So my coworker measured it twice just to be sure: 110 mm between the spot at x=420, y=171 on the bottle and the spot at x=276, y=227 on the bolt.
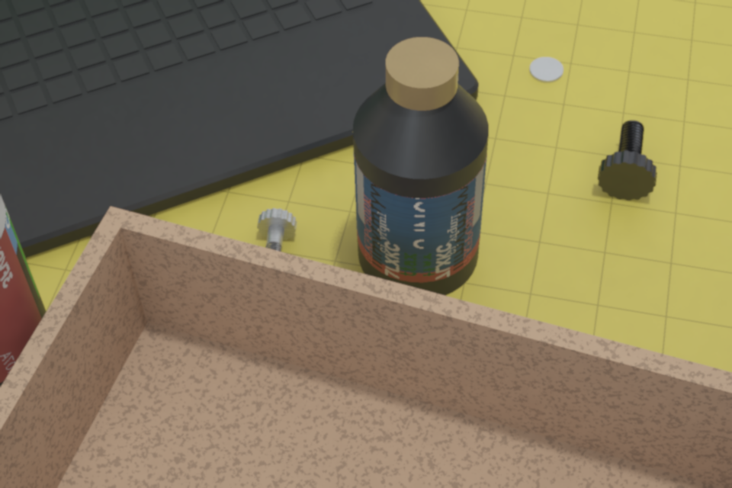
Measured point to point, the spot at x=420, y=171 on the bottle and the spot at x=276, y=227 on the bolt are 110 mm apart.
